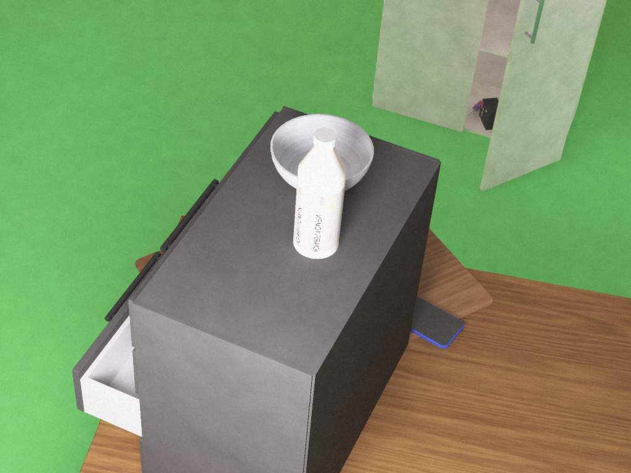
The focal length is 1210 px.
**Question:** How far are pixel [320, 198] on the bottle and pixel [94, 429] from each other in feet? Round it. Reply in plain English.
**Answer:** 4 ft

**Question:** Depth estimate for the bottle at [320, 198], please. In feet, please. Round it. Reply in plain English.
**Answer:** Roughly 5 ft from the viewpoint.

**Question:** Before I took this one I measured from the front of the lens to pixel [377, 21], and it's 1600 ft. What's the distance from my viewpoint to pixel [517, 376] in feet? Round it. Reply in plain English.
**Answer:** Roughly 7 ft from the viewpoint.

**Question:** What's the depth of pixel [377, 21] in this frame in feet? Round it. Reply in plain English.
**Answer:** It looks closer to 13 ft, so I'd double-check that 1600 ft.

